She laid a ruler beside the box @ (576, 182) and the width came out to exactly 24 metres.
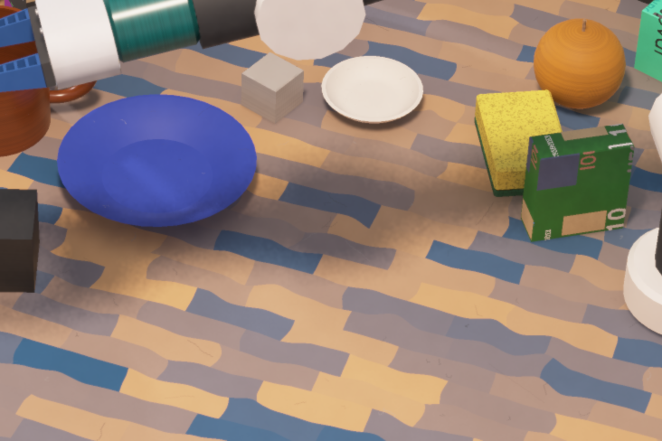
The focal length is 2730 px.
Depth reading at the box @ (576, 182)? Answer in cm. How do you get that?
24 metres can't be right, so I'll go by the picture.
Real size ~ 7.6 cm
Endpoints: (523, 190), (630, 175)
Size in pixels = sqrt((630 - 523)**2 + (190 - 175)**2) = 108 px
Distance = focal length * real size / size in pixels = 2730 * 7.6 / 108 = 192.1 cm
